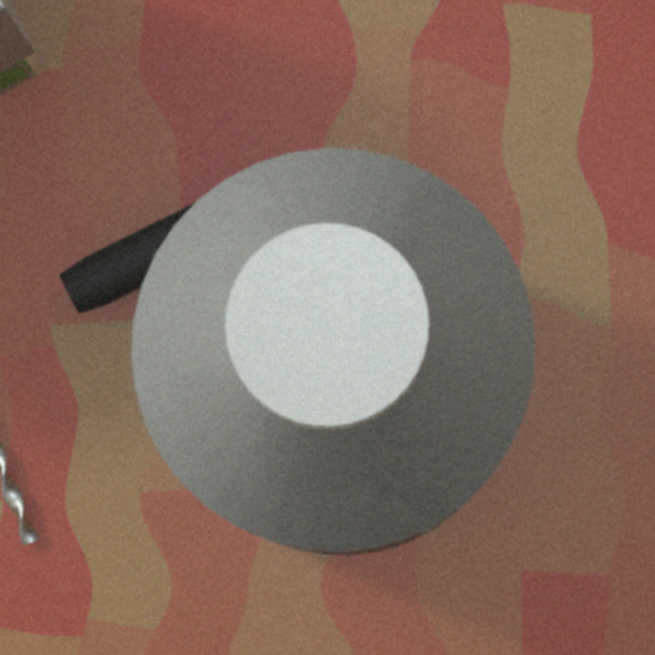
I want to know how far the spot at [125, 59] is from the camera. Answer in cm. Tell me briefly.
About 63.6 cm.
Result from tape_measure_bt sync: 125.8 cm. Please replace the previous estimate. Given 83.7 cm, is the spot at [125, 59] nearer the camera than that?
no
